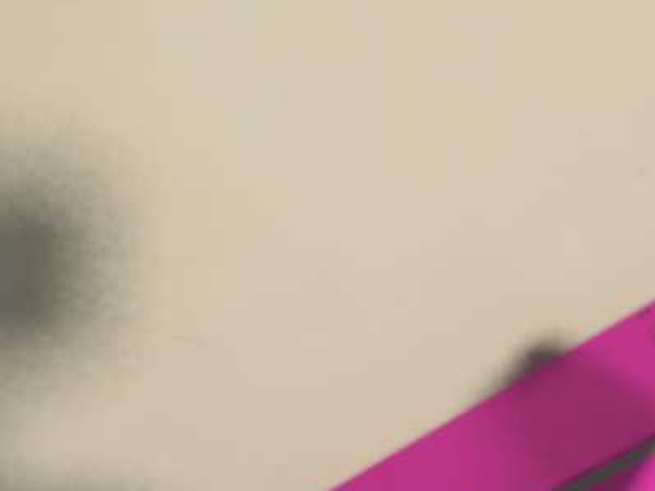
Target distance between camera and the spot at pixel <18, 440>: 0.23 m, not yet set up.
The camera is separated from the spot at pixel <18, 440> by 0.174 m.
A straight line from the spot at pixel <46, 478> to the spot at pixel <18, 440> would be 0.012 m long.
